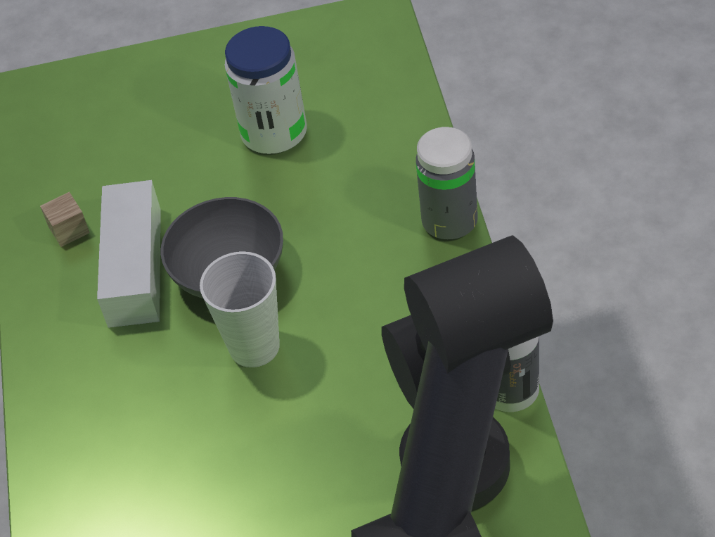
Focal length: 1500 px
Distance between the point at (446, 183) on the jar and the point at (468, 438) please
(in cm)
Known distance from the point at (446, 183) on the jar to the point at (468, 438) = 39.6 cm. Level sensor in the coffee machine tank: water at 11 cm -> 39.6 cm
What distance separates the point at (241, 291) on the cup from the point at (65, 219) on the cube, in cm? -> ~20.6 cm
